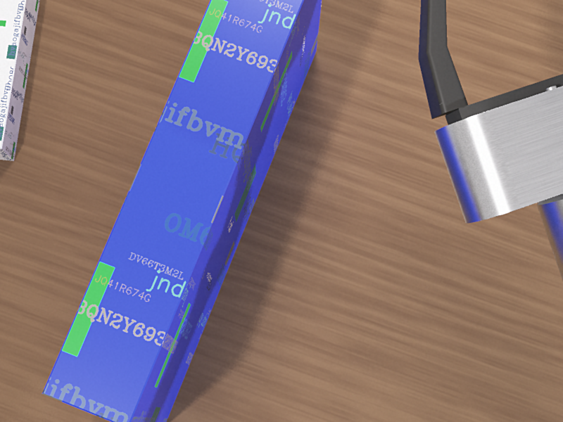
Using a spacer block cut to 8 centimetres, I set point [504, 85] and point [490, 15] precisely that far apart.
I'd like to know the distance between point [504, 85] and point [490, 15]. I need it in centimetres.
8
